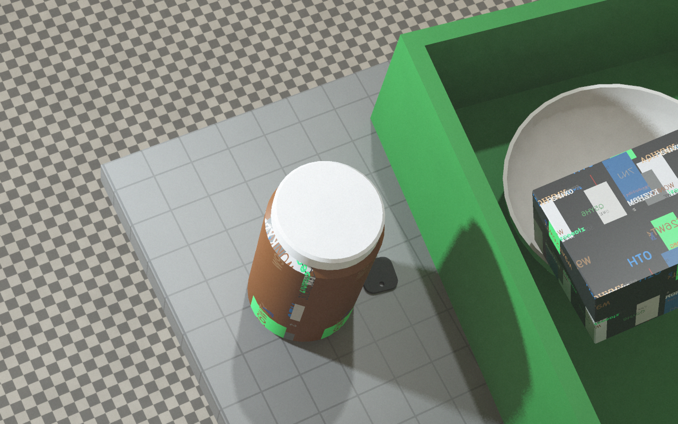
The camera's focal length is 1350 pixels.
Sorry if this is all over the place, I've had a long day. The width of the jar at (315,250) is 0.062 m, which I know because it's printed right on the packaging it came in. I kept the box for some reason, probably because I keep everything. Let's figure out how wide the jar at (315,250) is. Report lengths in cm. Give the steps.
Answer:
True size ≈ 6.2 cm (your figure)
So the width is 6.2 cm.
